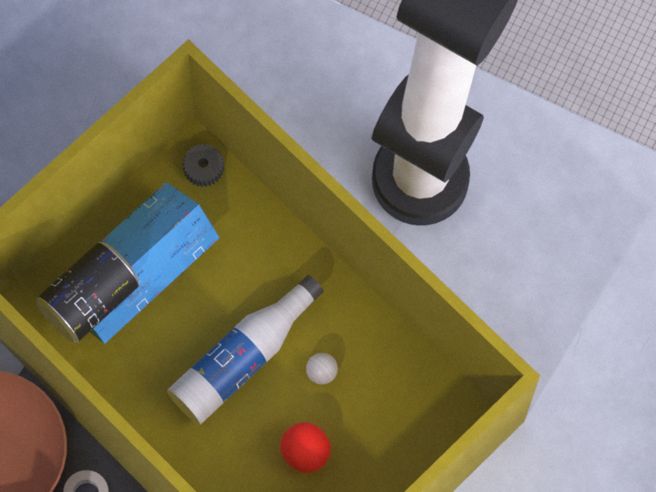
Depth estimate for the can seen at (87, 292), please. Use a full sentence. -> Along the camera's viewing axis, the can seen at (87, 292) is 3.16 m out.
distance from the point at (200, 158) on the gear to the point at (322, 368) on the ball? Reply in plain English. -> Straight-line distance, the point at (200, 158) on the gear to the point at (322, 368) on the ball: 0.33 m.
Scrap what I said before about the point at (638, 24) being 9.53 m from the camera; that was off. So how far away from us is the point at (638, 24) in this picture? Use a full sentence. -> The camera is separated from the point at (638, 24) by 4.43 m.
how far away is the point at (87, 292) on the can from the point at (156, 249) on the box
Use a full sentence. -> The straight-line distance between the point at (156, 249) on the box and the point at (87, 292) on the can is 0.14 m.
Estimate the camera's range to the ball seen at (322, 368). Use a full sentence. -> The ball seen at (322, 368) has a depth from the camera of 3.27 m.
